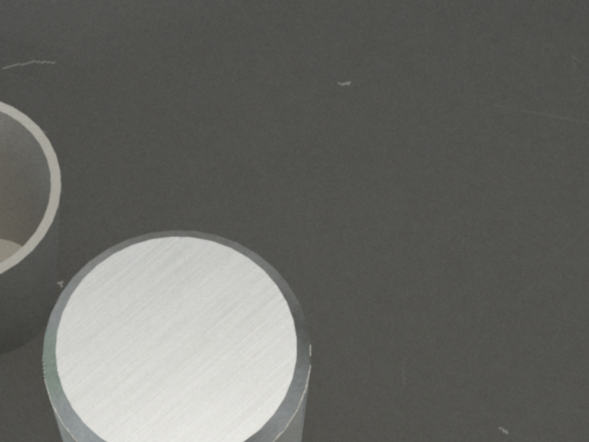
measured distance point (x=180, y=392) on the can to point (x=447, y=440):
14.2 centimeters
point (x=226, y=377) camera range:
42.7 centimeters
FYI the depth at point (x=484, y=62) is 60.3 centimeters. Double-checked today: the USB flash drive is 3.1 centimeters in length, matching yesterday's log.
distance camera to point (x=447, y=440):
53.6 centimeters
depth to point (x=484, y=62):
60.3 centimeters
